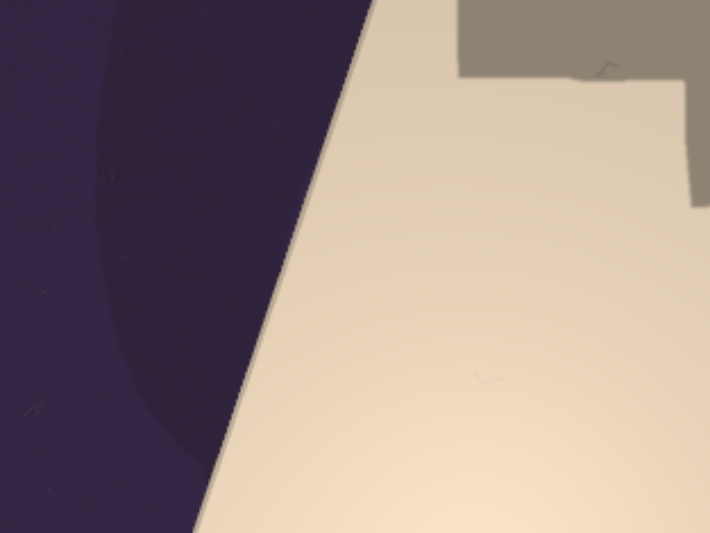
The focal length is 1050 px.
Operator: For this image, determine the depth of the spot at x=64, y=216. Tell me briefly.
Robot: I'd estimate 130.5 centimetres.
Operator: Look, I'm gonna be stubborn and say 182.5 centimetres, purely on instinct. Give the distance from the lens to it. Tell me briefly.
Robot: Looks like 130.5 centimetres.
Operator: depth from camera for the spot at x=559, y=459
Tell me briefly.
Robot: It's 30.4 centimetres away.
